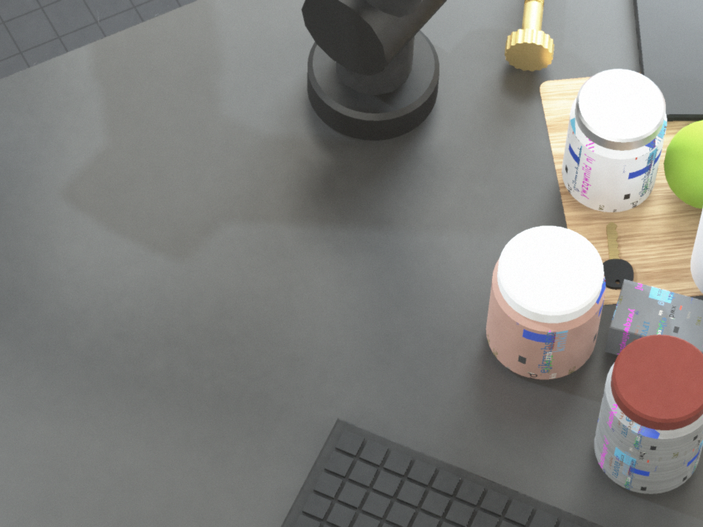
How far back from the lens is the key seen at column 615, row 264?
7.1 feet
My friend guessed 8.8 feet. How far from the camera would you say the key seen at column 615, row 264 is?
7.1 feet
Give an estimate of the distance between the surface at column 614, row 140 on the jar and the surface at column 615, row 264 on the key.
0.3 feet
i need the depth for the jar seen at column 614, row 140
7 feet
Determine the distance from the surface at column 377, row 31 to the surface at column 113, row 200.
0.8 feet
